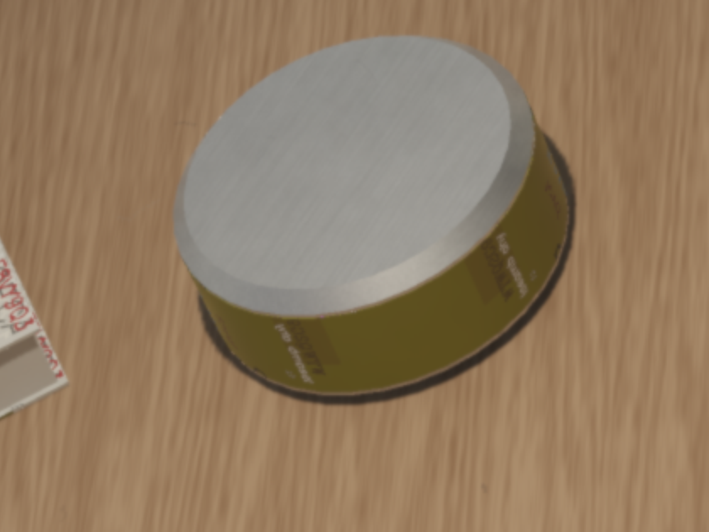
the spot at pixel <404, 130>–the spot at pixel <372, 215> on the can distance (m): 0.025
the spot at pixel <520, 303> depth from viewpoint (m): 1.143
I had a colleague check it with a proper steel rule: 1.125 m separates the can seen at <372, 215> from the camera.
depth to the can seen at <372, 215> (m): 1.125
